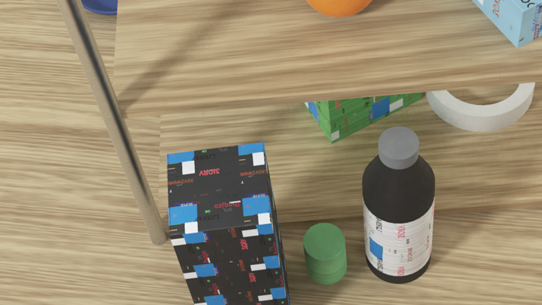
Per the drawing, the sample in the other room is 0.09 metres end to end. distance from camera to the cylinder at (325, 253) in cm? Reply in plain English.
The camera is 86.8 cm from the cylinder at (325, 253).
